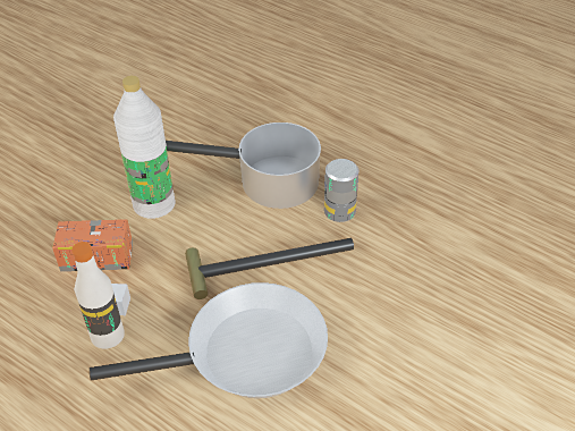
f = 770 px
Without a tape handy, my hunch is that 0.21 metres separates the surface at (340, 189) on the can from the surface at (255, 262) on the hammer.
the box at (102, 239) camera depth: 1.47 metres
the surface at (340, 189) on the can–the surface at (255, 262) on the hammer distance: 0.22 metres
